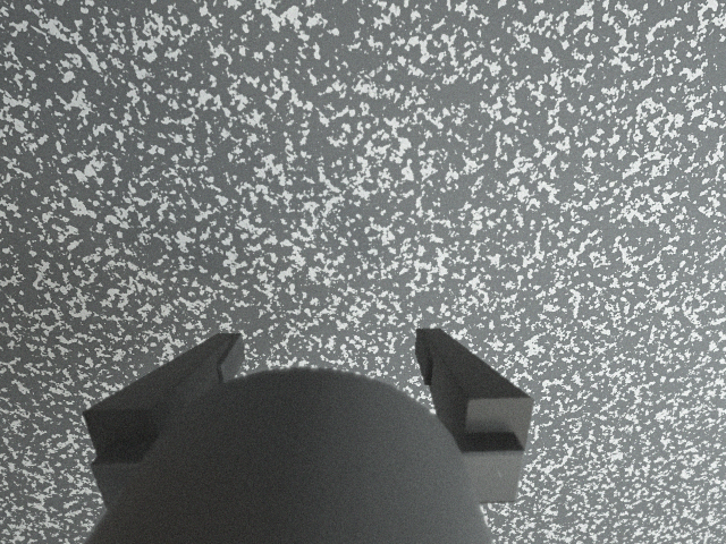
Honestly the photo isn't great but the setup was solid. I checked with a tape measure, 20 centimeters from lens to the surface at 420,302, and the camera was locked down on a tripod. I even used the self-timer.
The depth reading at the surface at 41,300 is 18.6 centimeters.
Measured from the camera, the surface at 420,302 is 20 centimeters away.
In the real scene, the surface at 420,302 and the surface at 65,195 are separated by 19.4 centimeters, point to point.
